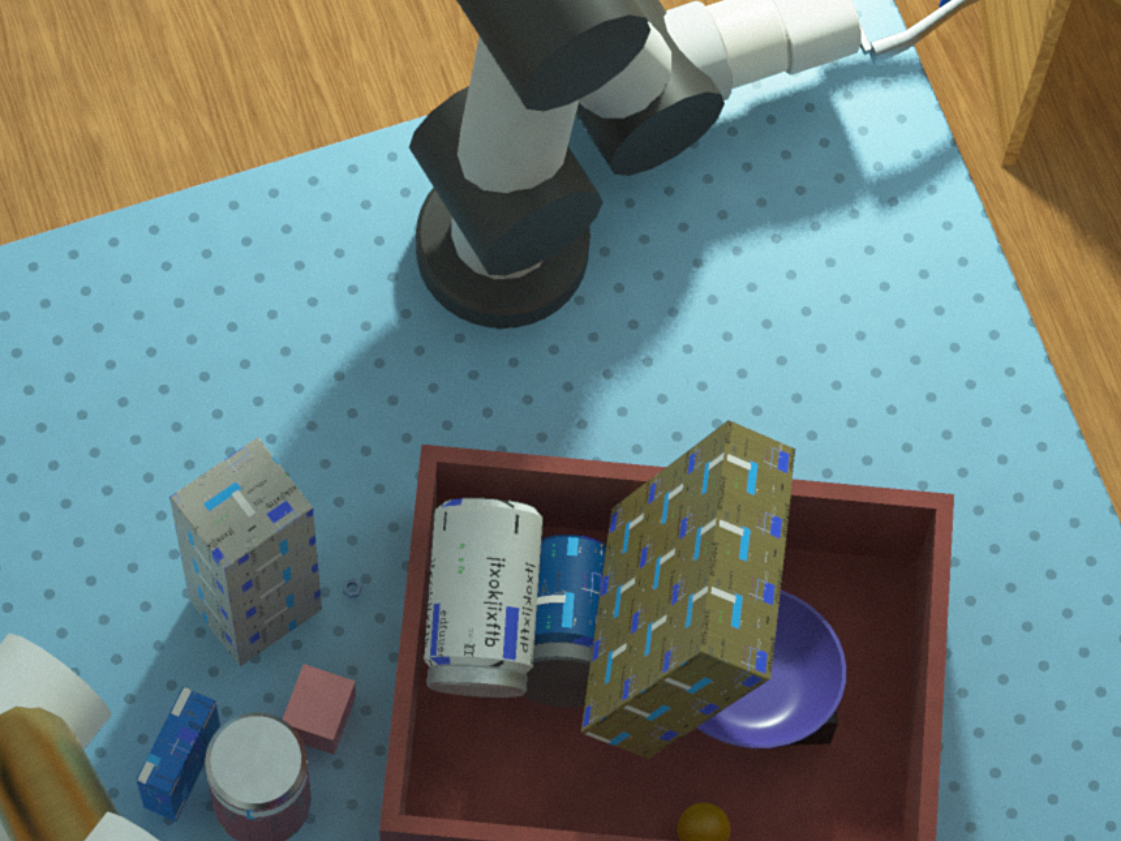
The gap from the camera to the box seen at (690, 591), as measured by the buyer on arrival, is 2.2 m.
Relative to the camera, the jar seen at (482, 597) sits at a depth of 2.3 m.
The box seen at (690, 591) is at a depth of 2.2 m.
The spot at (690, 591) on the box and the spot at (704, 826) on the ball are 0.2 m apart.
